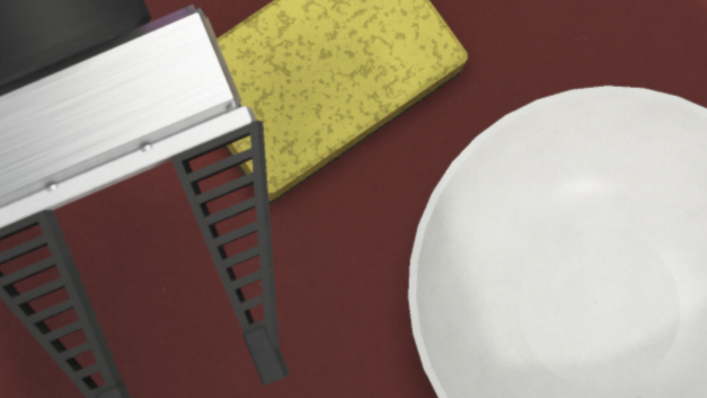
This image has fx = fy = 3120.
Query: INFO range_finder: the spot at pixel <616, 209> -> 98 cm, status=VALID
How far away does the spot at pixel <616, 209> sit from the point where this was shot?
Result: 98 cm
